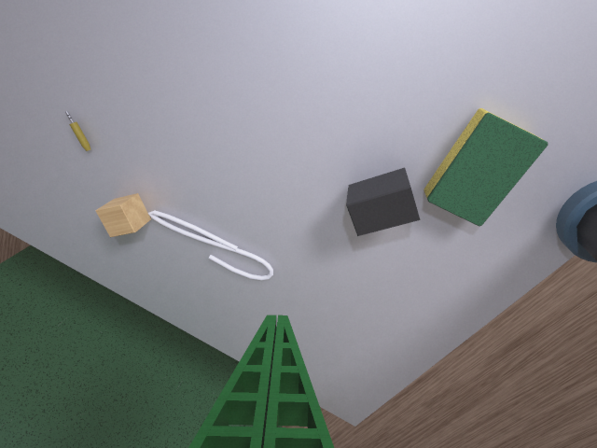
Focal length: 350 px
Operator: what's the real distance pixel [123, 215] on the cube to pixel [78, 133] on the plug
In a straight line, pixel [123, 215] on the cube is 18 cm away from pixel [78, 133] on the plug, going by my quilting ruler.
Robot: 18 cm
